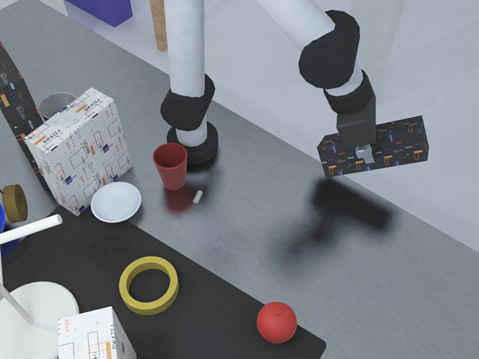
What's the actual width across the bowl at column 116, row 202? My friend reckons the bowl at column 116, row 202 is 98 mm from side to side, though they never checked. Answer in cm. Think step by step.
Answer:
Distance from the camera ≈ 94.9 cm
Opposite edges: (93, 213), (138, 190)
Size in the image = √((138 - 93)² + (213 - 190)²) = 51 px
Focal length ≈ 490 px
Physical size = distance from the camera × size in the image / focal length = 94.9 × 51 / 490 = 9.9 cm
